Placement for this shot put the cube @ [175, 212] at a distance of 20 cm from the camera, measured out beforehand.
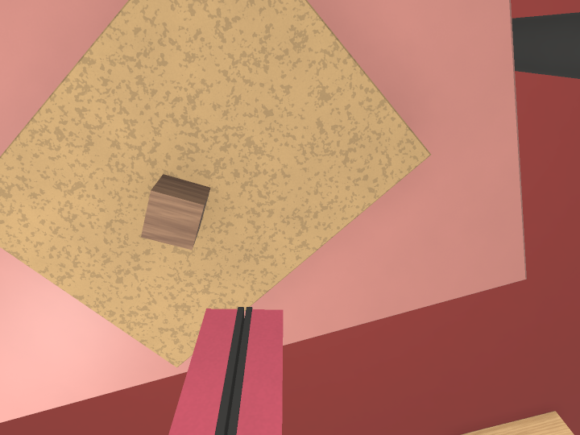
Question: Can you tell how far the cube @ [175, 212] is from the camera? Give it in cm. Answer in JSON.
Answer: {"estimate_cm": 20}

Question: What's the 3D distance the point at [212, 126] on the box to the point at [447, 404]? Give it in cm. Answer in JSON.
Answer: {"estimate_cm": 170.6}

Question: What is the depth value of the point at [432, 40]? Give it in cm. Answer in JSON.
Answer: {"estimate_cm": 23.2}

